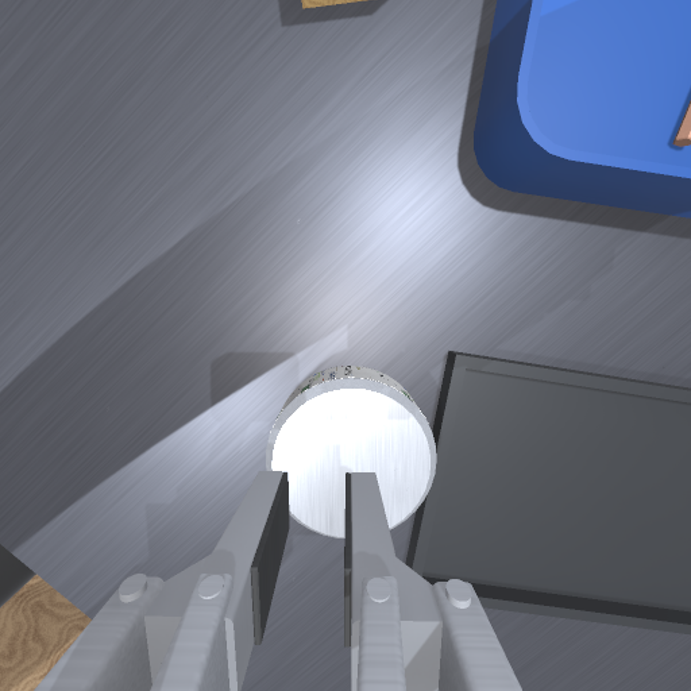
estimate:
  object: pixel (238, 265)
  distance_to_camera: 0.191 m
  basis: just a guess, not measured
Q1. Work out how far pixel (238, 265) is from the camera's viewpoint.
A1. 0.176 m.

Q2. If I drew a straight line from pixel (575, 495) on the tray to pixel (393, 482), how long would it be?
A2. 0.124 m.

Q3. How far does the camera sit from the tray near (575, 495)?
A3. 0.198 m.

